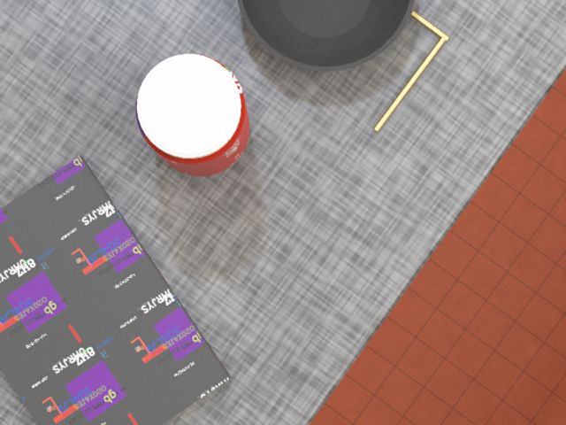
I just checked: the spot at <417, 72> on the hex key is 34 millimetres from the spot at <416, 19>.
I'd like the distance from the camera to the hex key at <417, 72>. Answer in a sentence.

The camera sees the hex key at <417, 72> at a depth of 1028 millimetres.

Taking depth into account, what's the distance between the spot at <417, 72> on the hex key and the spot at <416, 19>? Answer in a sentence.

In the real scene, the spot at <417, 72> on the hex key and the spot at <416, 19> are separated by 34 millimetres, point to point.

